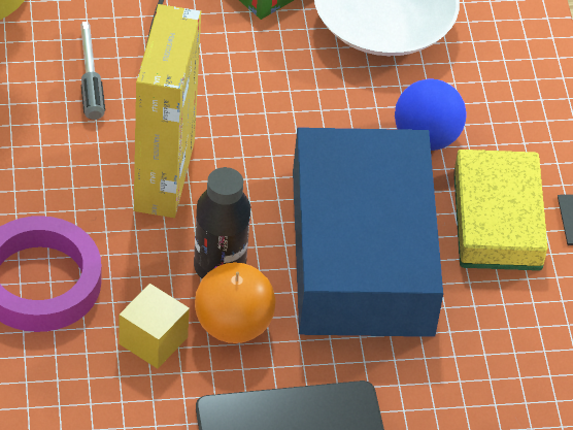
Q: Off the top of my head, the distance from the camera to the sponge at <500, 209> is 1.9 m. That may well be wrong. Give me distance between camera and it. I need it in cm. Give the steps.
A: Real size ≈ 7.6 cm
Endpoints: (457, 212), (543, 207)
Size in the image = sqrt((543 - 457)^2 + (212 - 207)^2) = 86 px
Focal length ≈ 2310 px
Distance = focal length * real size / size in the image = 2310 * 7.6 / 86 = 204.1 cm
